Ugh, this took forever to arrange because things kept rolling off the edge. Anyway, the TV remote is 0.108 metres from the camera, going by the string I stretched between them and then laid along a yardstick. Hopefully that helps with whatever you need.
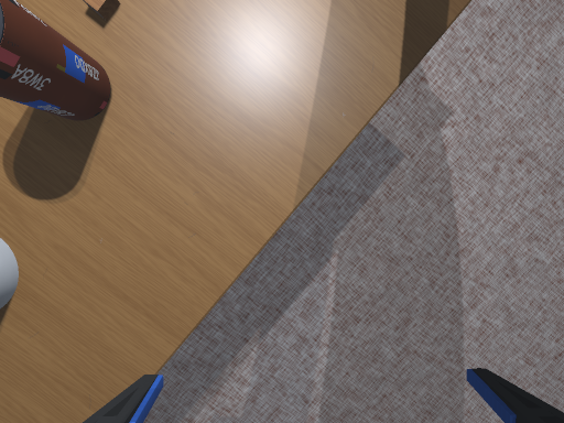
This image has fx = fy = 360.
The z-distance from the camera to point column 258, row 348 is 1.167 metres.
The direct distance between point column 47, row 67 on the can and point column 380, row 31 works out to 0.252 metres.
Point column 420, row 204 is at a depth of 1.164 metres.
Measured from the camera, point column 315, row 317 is 1.171 metres away.
